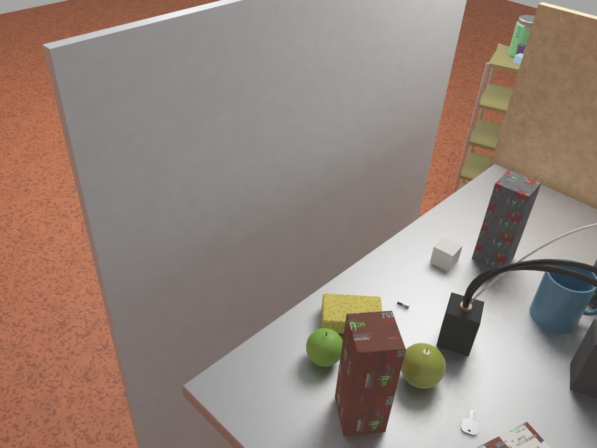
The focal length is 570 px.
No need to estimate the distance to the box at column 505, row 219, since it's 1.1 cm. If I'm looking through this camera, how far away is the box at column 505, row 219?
1.1 cm can't be right. It looks like about 1.128m.
